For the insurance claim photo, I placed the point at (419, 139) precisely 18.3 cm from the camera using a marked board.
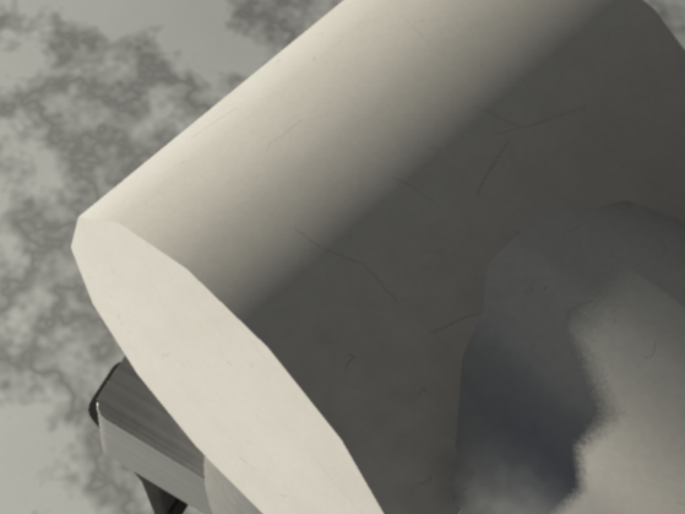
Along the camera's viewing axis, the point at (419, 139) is 18.3 cm out.
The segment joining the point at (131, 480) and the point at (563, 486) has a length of 42.5 cm.
